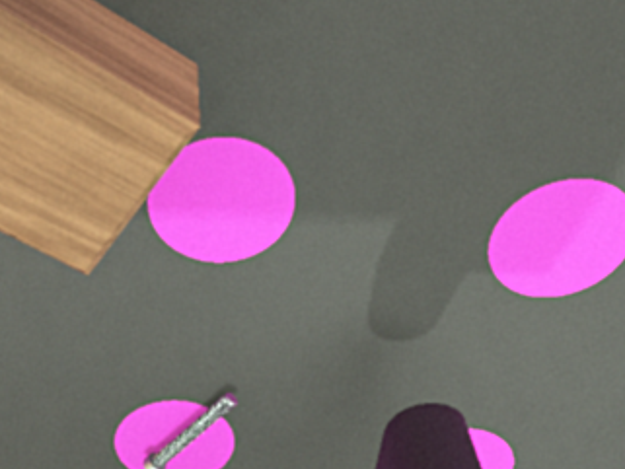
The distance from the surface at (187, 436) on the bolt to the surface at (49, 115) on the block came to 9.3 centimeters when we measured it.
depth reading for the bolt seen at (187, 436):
20.1 centimeters
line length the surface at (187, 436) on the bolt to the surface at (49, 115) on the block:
9.3 centimeters
